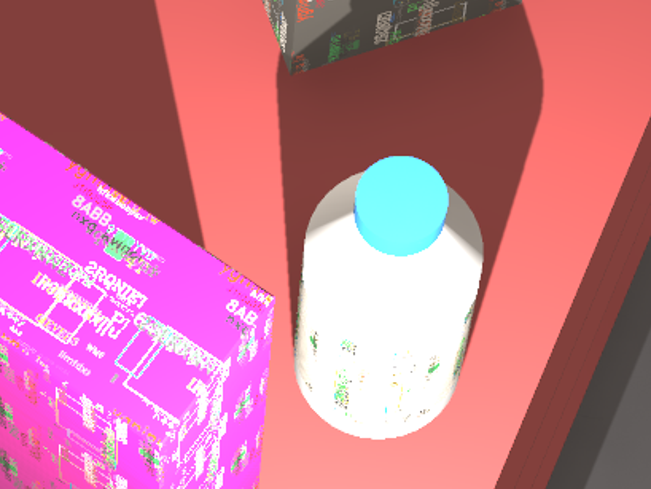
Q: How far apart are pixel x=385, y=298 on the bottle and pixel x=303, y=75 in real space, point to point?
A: 0.18 m
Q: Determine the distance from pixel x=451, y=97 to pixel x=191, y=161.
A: 0.1 m
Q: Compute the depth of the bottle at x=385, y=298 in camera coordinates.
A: 1.53 m
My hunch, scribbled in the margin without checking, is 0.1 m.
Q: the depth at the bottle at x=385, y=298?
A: 1.53 m
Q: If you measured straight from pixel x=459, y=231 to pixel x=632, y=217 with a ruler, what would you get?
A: 0.48 m
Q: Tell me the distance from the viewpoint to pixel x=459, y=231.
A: 1.53 m
